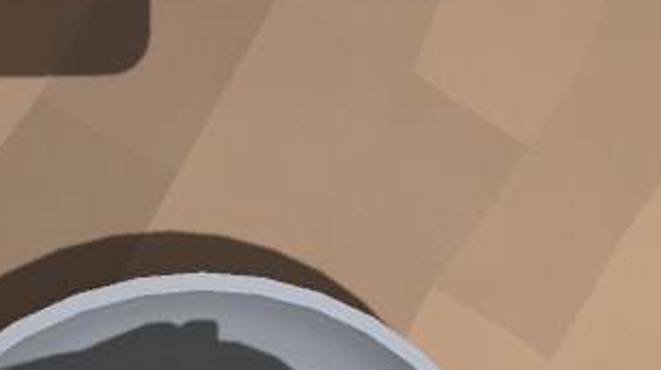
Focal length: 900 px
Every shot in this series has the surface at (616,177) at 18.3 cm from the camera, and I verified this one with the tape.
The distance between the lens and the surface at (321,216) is 17 cm.
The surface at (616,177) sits 18.3 cm from the camera.
